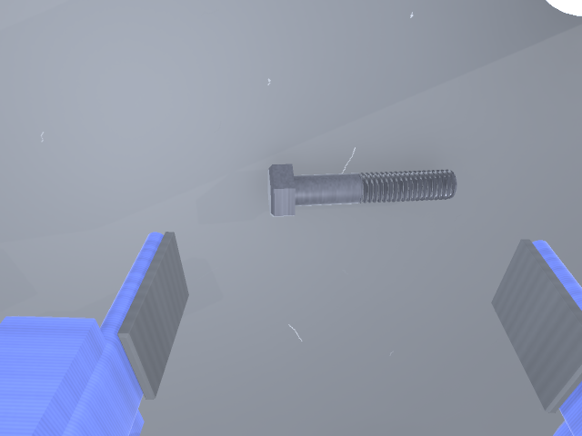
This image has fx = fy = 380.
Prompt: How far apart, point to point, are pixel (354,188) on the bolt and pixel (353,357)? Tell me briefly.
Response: roughly 9.2 cm

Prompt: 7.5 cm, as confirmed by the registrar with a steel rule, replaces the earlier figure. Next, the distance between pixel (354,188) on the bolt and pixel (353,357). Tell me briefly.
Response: It comes to 7.5 cm.

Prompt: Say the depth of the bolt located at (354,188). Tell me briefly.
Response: The depth is 9.6 cm.

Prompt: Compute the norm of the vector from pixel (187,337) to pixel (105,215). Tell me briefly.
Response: Straight line: 5 cm.

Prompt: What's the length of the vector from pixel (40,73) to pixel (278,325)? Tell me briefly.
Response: 9.6 cm

